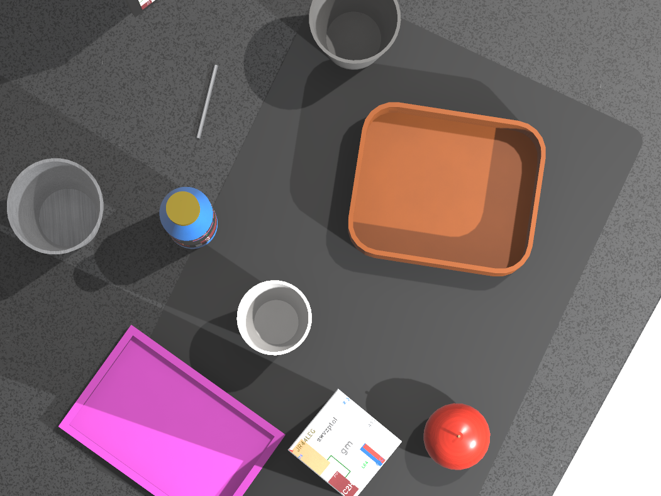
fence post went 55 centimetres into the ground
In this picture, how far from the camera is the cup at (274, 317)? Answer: Somewhere near 222 centimetres.
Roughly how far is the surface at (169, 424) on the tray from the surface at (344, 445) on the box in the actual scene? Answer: Estimated: 24 centimetres.
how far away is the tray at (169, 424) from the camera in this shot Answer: The tray at (169, 424) sits about 221 centimetres away.
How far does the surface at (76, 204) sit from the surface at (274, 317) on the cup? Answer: Close to 22 centimetres.
